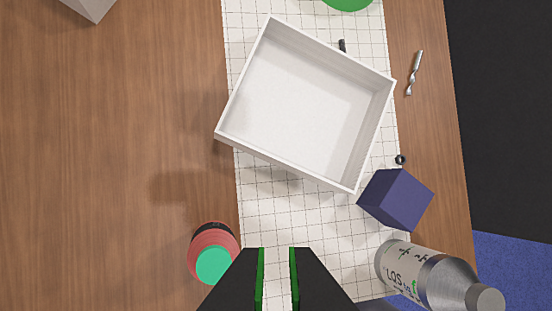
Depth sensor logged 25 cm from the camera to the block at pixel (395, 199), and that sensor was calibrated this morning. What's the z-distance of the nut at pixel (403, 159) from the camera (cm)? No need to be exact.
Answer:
30 cm
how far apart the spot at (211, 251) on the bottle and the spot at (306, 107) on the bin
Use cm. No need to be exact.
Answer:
16 cm
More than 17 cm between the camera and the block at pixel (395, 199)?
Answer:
yep
